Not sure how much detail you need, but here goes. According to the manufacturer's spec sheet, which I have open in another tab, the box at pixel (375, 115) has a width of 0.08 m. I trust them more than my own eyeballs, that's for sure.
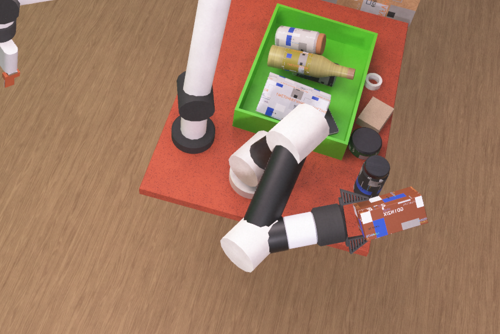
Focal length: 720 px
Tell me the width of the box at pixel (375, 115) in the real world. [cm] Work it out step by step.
Physical size = 8.0 cm, as given
So the width is 8.0 cm.
